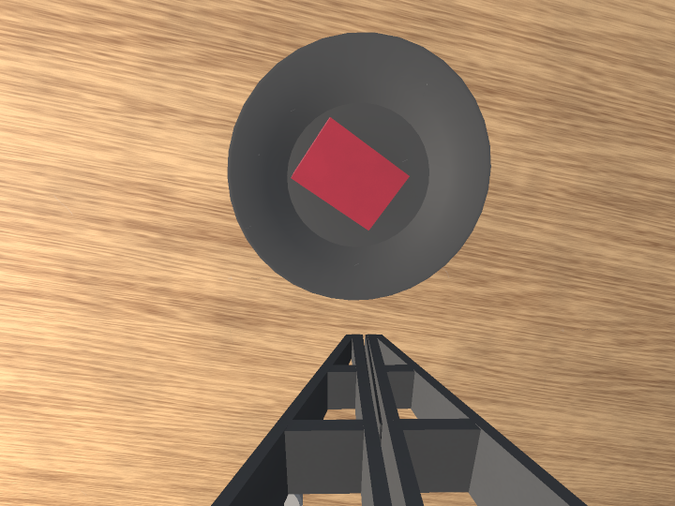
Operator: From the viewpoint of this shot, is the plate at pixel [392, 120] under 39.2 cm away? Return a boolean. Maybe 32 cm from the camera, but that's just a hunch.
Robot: True
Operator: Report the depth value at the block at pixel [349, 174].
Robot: 27.8 cm.
